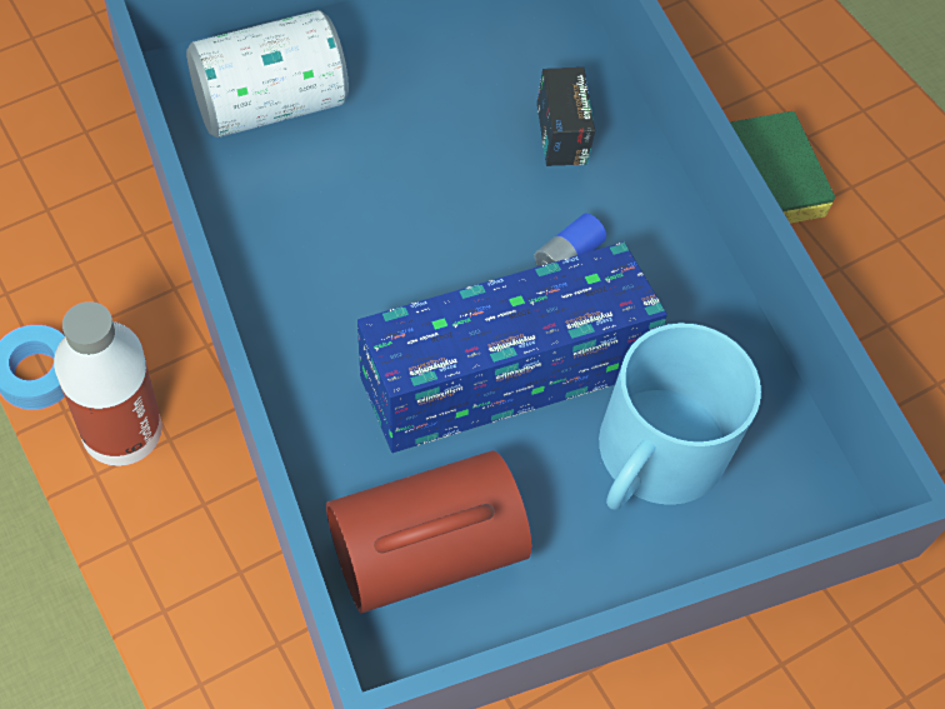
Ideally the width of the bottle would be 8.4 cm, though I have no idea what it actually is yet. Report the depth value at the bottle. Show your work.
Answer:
True size ≈ 5.5 cm
Edges: (65, 398), (147, 368)
Size in the image = √((147 - 65)² + (398 - 368)²) = 87 px
Focal length ≈ 1400 px
Depth = focal length × true size / size in the image = 1400 × 5.5 / 87 = 88.5 cm
